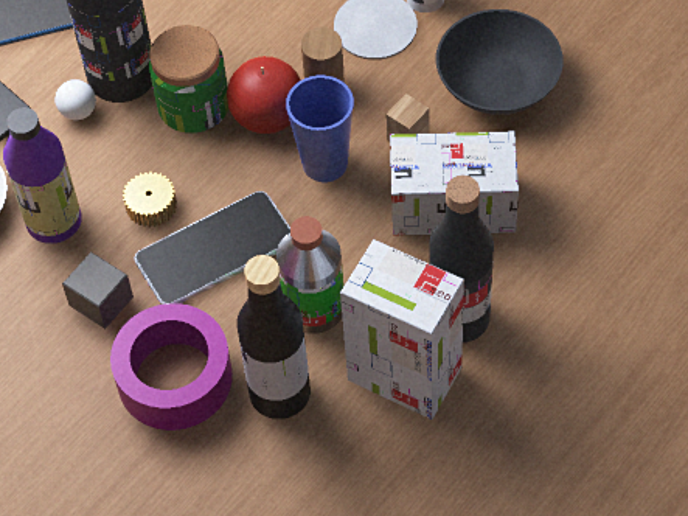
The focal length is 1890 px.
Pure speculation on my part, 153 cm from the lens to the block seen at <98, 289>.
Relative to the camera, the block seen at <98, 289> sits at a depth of 186 cm.
